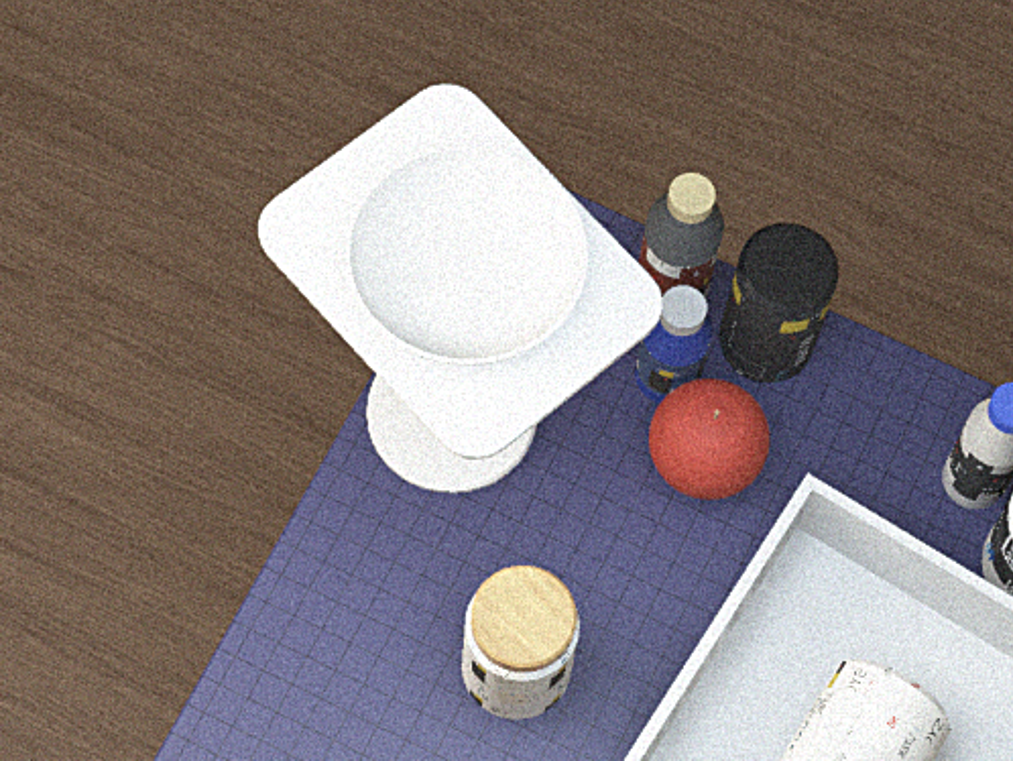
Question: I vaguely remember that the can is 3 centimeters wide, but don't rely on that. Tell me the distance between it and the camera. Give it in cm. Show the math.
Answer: Real span ≈ 6.4 cm
Edge pixels: (731, 287), (824, 318)
Span in pixels = √((824 - 731)² + (318 - 287)²) = 98 px
Focal length ≈ 2700 px
Depth = focal length · real span / span in pixels = 2700 · 6.4 / 98 = 176.3 cm
